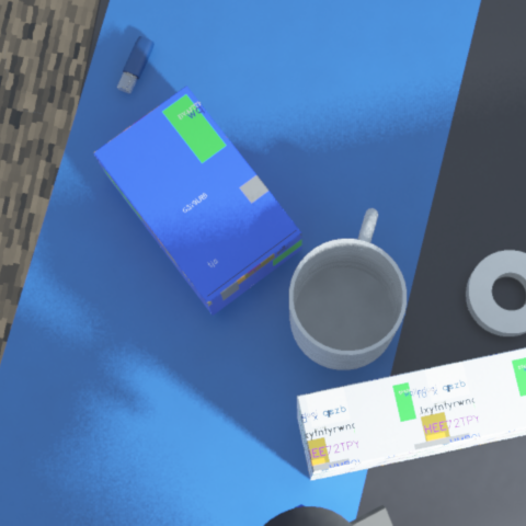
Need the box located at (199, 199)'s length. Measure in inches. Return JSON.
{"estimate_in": 6.4}
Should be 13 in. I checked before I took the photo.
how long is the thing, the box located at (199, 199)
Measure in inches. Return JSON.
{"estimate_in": 13}
